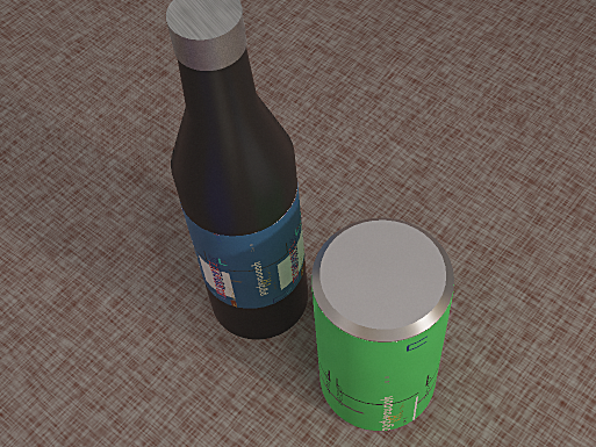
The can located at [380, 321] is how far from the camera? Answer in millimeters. Close to 380 millimetres.
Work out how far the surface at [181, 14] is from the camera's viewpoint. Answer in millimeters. The camera is 338 millimetres from the surface at [181, 14].
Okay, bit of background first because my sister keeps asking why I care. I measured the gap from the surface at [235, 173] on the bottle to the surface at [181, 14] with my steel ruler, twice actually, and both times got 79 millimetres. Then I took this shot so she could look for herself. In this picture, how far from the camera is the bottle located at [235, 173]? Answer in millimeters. Depth: 386 millimetres.
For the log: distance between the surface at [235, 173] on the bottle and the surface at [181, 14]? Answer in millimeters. I get 79 millimetres.
